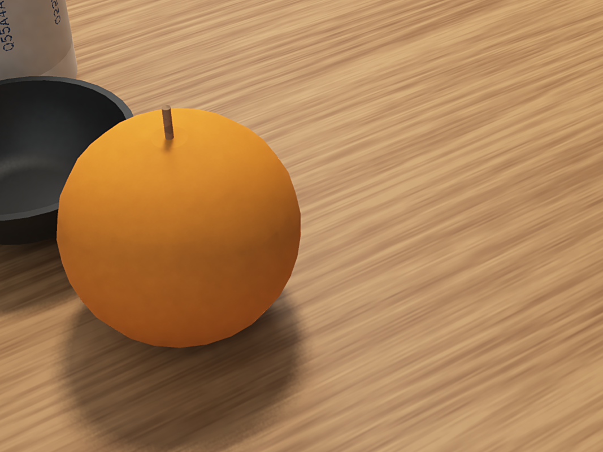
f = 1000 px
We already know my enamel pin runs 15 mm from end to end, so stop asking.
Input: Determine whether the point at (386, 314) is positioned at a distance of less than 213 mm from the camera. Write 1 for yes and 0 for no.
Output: 0
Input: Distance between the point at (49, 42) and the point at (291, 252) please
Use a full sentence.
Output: Going straight from the point at (49, 42) to the point at (291, 252) covers 167 mm.
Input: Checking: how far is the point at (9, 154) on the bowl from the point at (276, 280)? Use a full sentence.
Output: The Euclidean distance from the point at (9, 154) on the bowl to the point at (276, 280) measures 143 mm.
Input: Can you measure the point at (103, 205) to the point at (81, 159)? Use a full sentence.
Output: The direct distance between the point at (103, 205) and the point at (81, 159) works out to 25 mm.
